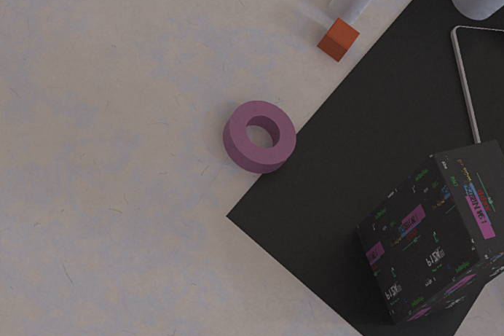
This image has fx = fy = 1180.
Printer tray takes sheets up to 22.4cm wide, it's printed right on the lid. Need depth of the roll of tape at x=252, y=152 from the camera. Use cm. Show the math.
Real span ≈ 6.1 cm
Edge pixels: (230, 116), (287, 157)
Span in the image = √((287 - 230)² + (157 - 116)²) = 70 px
Distance from the camera = focal length × real span / span in the image = 1180 × 6.1 / 70 = 102.8 cm
